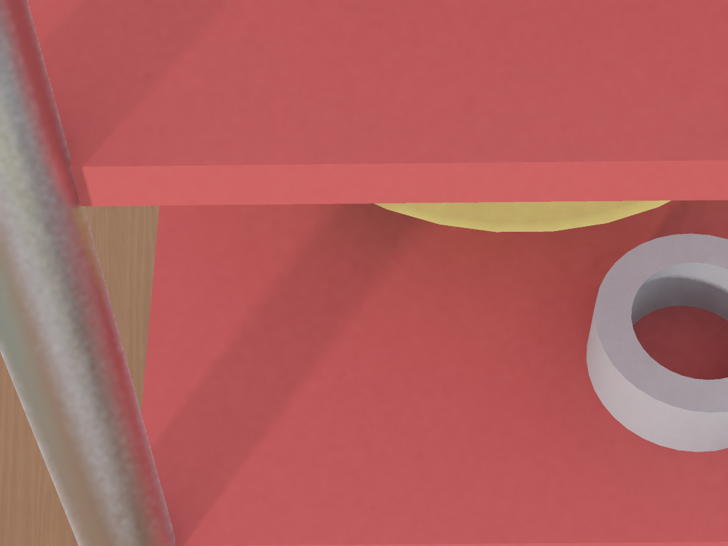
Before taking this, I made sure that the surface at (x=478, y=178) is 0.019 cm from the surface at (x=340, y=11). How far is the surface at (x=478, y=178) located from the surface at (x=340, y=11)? That 0.019 cm doesn't fit this picture. I'd estimate 3.8 cm.
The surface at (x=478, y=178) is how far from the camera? Approx. 23.9 cm.
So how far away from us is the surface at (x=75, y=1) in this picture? Approx. 25.5 cm.
